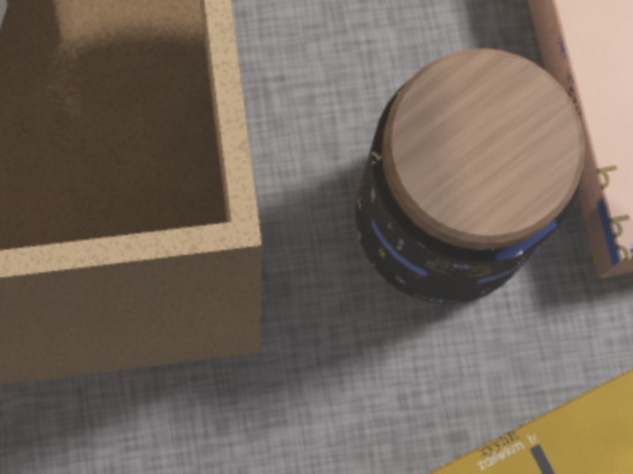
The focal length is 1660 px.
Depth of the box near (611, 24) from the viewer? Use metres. about 0.596 m
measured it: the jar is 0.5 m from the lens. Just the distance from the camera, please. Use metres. 0.5 m
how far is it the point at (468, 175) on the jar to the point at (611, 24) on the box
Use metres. about 0.124 m
